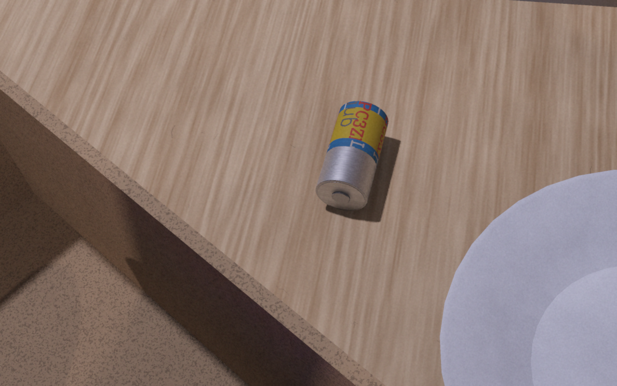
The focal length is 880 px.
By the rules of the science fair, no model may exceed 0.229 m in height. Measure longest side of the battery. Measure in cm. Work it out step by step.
Depth ≈ 43.6 cm
Edges: (337, 208), (367, 102)
Size in the image = √((367 - 337)² + (208 - 102)²) = 110 px
Real size = depth × size in the image / focal length = 43.6 × 110 / 880 = 5.5 cm
